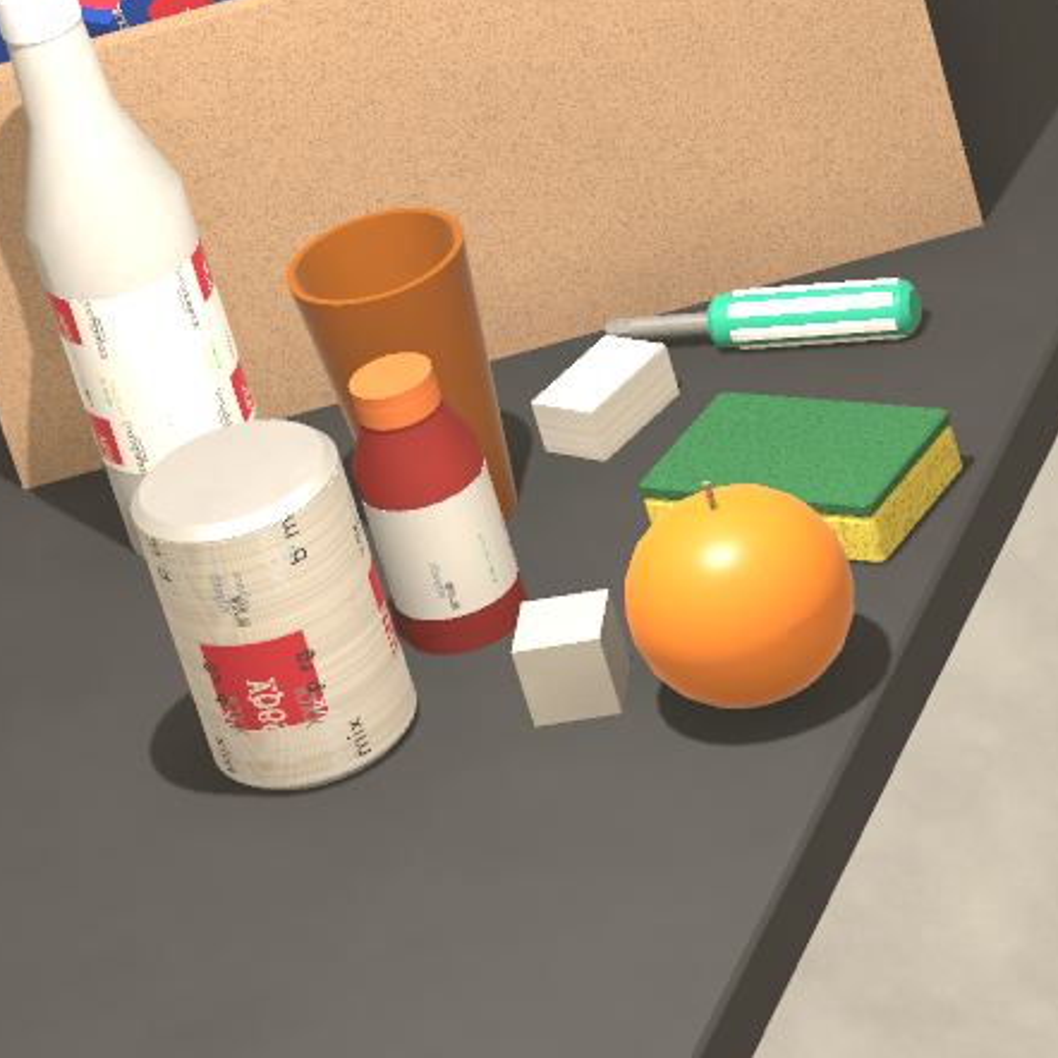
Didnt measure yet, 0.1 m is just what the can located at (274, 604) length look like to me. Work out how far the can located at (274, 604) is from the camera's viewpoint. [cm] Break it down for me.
True size ~ 12.7 cm
Opposite edges: (216, 429), (333, 779)
Size in pixels = sqrt((333 - 216)**2 + (779 - 429)**2) = 369 px
Focal length ~ 6340 px
Depth = focal length * true size / size in pixels = 6340 * 12.7 / 369 = 218.2 cm
